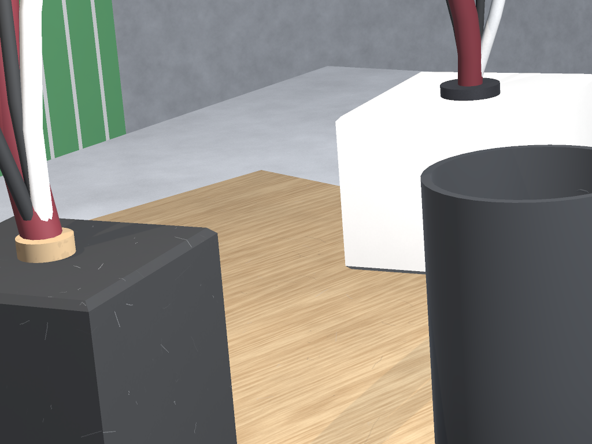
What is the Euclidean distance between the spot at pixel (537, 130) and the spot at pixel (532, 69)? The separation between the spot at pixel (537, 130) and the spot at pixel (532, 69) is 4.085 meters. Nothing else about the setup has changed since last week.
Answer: 4.085 meters
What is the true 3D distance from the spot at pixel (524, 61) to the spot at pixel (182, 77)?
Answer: about 1.135 meters
